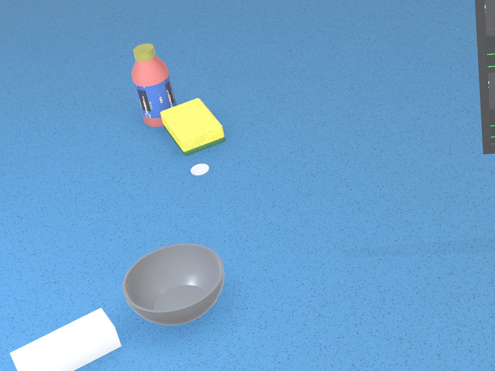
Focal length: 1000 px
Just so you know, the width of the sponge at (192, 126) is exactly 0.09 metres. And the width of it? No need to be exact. 0.09 metres
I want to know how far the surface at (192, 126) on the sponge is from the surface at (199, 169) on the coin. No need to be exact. ~0.1 metres
